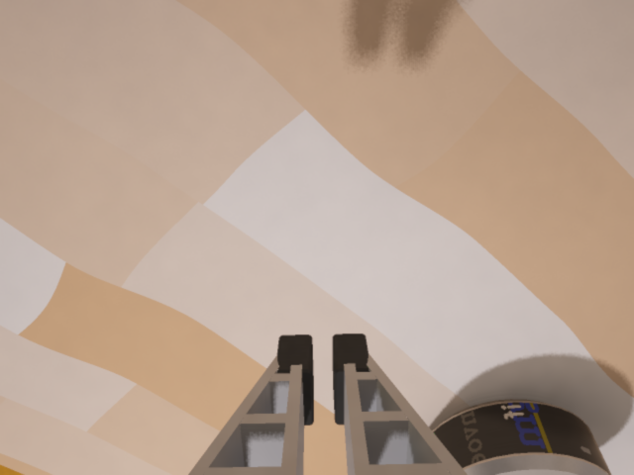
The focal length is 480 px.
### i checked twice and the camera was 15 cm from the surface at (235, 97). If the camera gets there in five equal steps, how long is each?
3 cm

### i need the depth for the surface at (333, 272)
18.7 cm

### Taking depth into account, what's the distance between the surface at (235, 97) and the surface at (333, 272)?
7.5 cm

